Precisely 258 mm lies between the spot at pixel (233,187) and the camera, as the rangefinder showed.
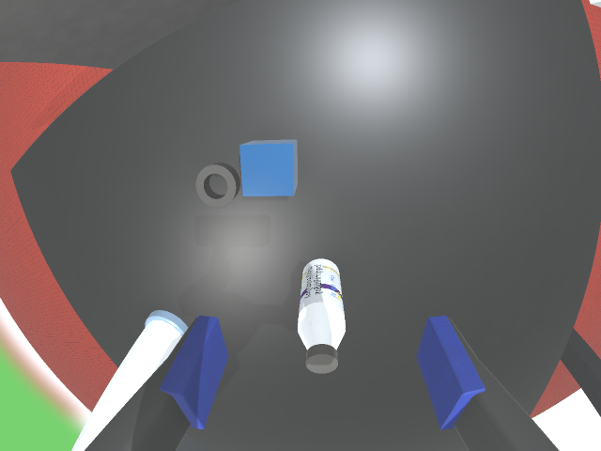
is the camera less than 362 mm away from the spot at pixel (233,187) yes
